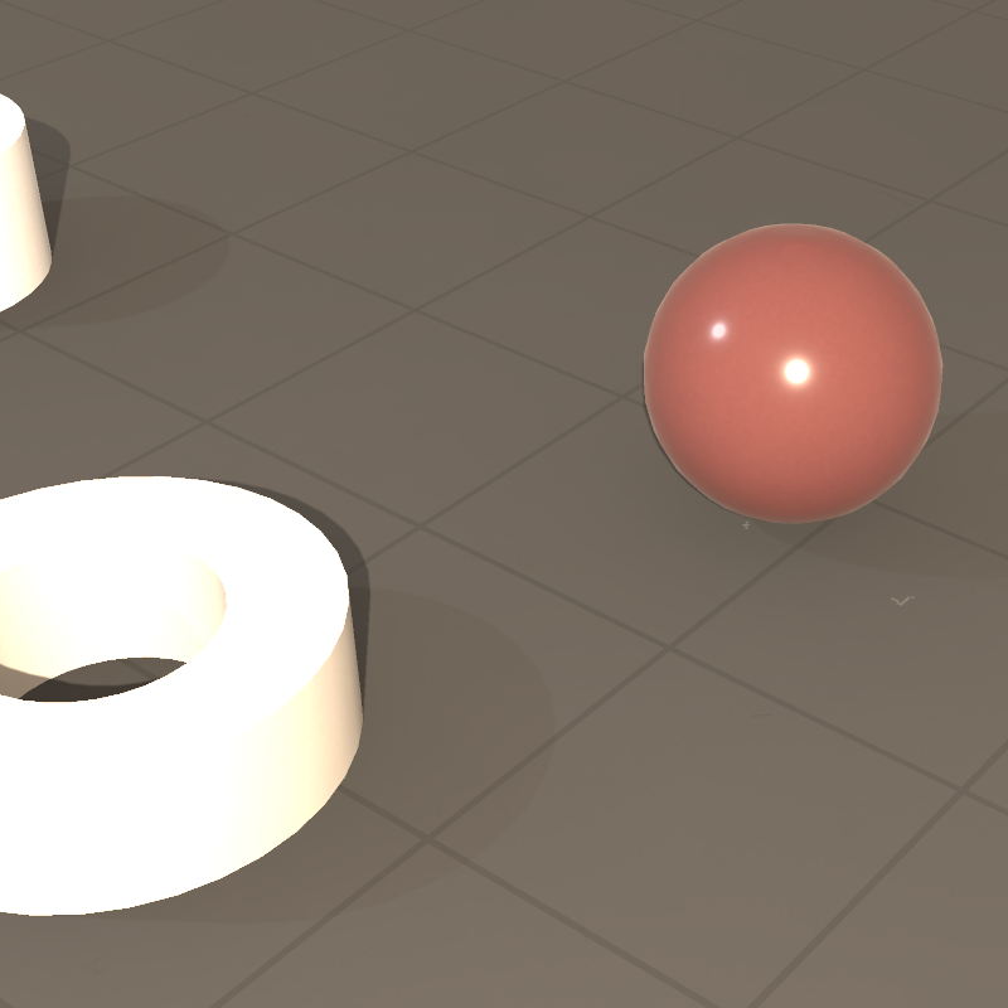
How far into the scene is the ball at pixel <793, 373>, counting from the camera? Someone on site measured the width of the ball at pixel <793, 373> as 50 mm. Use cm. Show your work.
True span ≈ 5.0 cm (your figure)
Edges: (687, 479), (898, 268)
Span in pixels = √((898 − 687)² + (479 − 268)²) = 298 px
Focal length ≈ 2010 px
Depth = focal length × true span ÷ span in pixels = 2010 × 5.0 ÷ 298 = 33.7 cm
